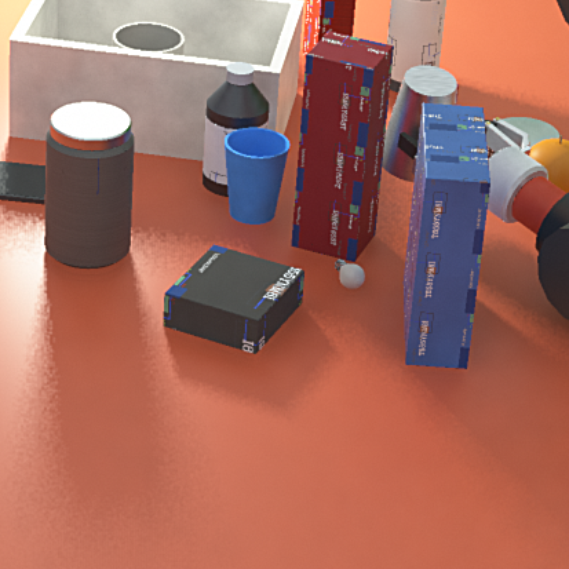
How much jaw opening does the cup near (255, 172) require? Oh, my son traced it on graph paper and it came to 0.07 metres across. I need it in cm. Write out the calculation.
Actual span ≈ 7.0 cm (given)
Answer: 7.0 cm
